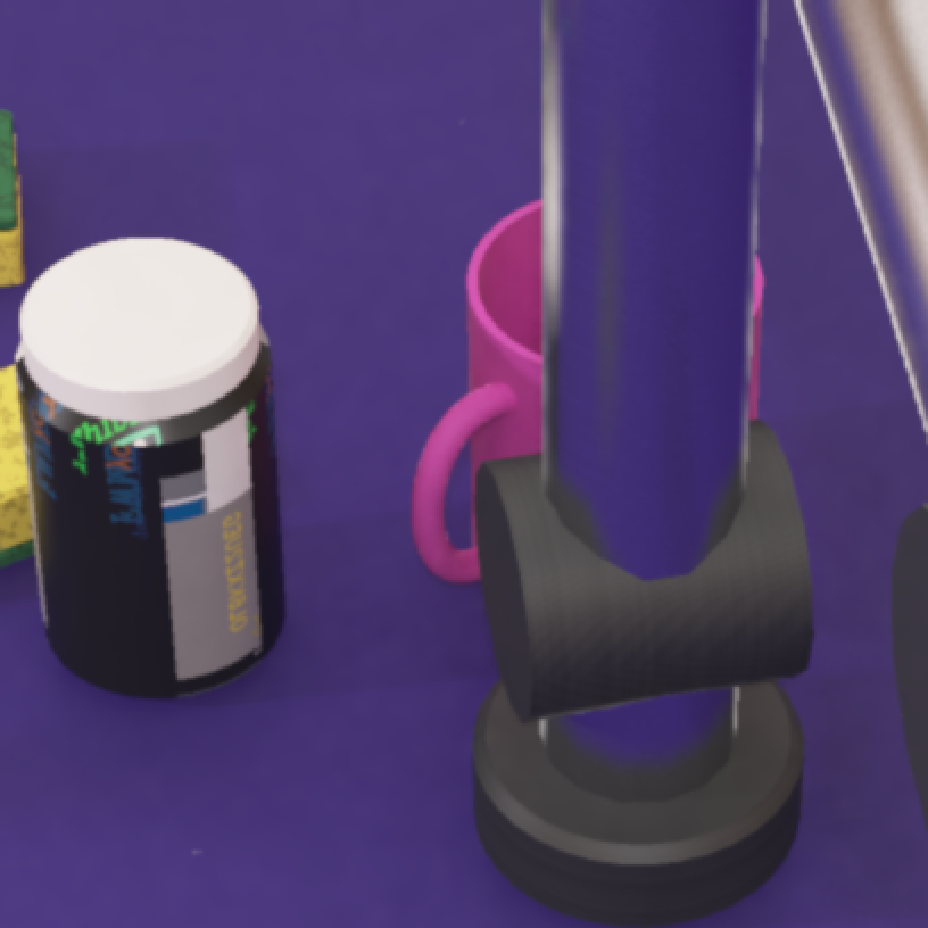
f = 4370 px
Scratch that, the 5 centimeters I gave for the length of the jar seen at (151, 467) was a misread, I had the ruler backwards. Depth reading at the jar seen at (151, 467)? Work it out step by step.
Actual size ≈ 14.1 cm
Edges: (136, 239), (163, 697)
Size in pixels = sqrt((163 - 136)^2 + (697 - 239)^2) = 459 px
Depth = focal length * actual size / size in pixels = 4370 * 14.1 / 459 = 134.2 cm
